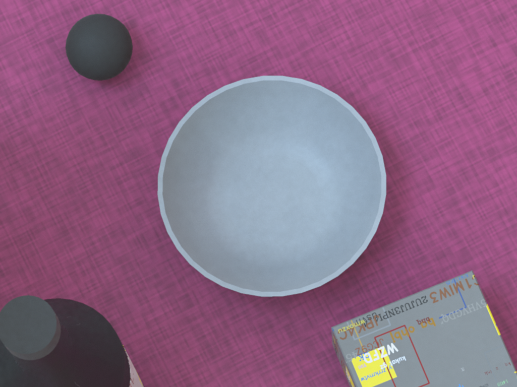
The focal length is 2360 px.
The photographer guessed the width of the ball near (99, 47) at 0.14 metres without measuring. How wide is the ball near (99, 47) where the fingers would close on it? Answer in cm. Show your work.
Depth ≈ 150.5 cm
Edges: (65, 47), (132, 47)
Span in pixels = 132 - 65 = 67 px
True span = depth · span in pixels / focal length = 150.5 · 67 / 2360 = 4.3 cm
